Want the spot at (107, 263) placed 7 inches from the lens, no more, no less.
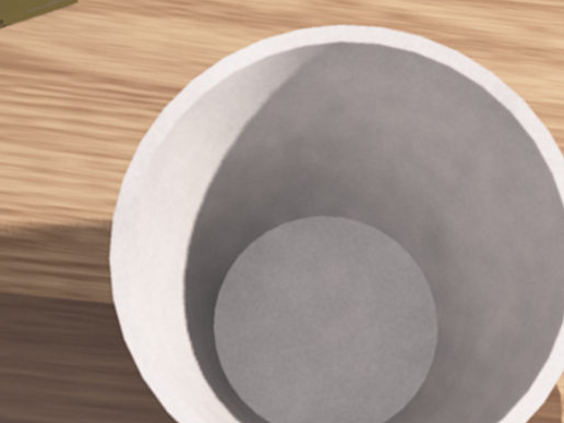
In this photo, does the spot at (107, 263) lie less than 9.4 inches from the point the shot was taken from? No
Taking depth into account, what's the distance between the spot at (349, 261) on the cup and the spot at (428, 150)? Approximately 2.1 inches.
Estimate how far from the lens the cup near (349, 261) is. Roughly 13.2 inches.
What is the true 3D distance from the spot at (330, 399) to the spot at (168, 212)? About 3 inches apart.
